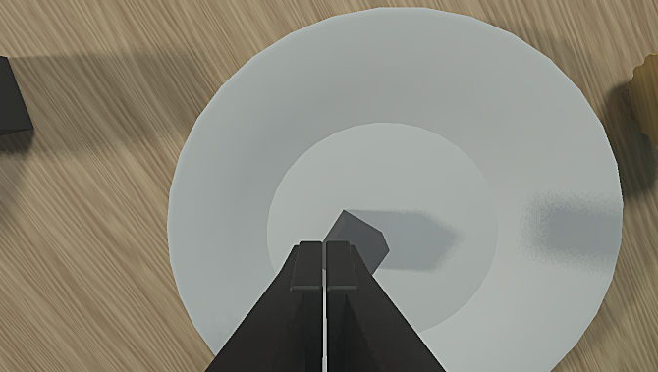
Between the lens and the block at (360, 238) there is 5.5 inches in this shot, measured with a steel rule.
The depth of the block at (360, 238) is 5.5 inches.
